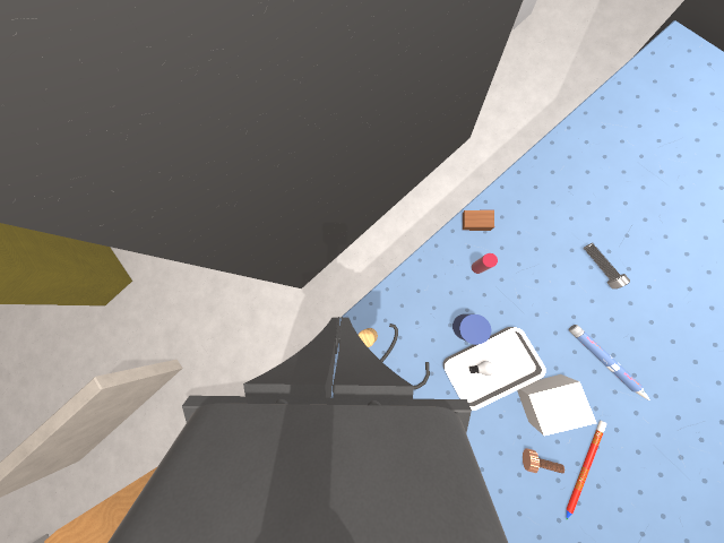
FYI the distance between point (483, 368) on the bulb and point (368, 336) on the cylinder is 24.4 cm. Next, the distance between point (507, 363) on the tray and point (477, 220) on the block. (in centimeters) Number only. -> 31.2
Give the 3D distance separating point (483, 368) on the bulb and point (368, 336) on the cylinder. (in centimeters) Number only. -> 24.4
